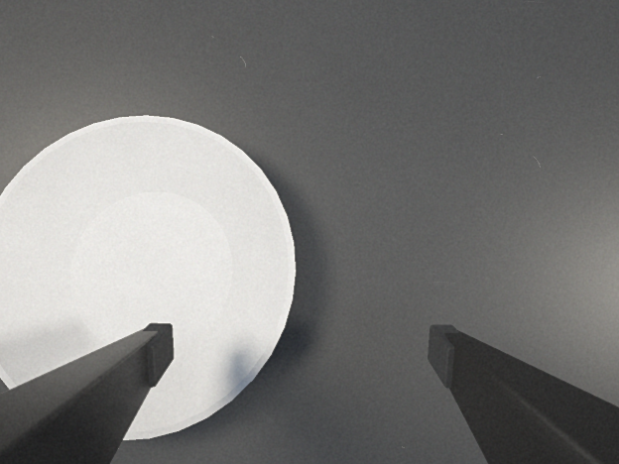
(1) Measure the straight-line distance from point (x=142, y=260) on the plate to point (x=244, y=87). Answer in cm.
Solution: 10.3 cm
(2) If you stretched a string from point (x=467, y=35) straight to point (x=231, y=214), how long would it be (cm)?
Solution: 15.8 cm
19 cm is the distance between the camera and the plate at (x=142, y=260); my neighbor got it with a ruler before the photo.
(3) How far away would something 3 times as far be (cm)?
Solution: 57 cm
